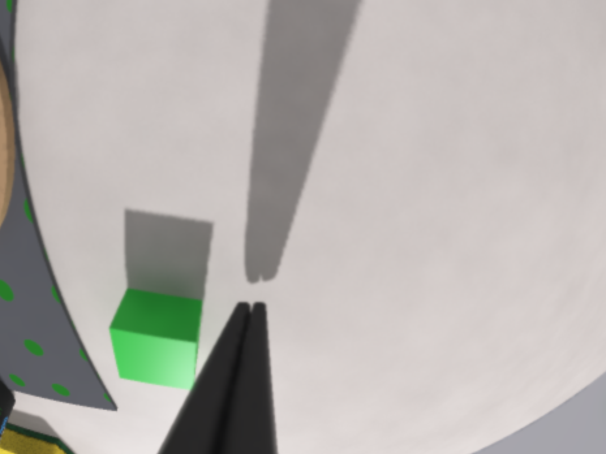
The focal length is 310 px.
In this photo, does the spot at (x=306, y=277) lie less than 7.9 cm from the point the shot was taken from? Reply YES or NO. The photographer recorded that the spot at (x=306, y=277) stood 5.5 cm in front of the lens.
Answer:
YES.
